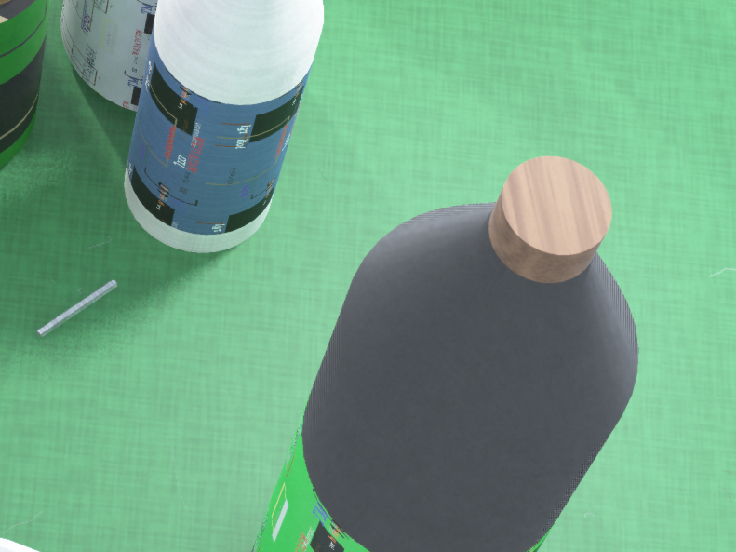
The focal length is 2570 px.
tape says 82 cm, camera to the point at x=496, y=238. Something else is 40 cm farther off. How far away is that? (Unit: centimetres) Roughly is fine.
122 cm
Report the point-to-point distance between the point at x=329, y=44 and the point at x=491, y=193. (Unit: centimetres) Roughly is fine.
about 11 cm
